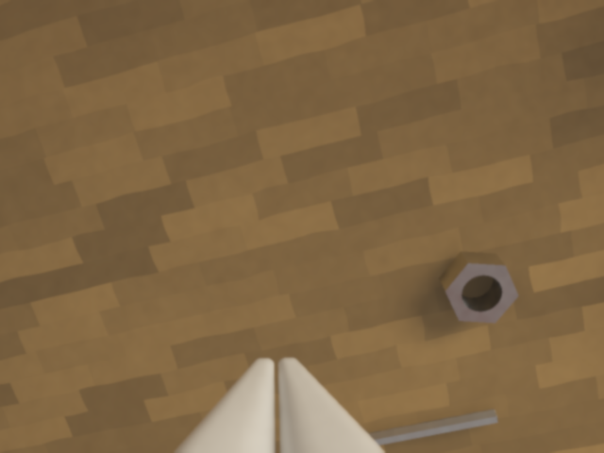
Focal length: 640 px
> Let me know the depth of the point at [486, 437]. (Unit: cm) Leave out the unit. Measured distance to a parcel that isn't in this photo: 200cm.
37.8
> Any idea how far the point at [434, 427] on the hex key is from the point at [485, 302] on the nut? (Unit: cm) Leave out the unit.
8.2
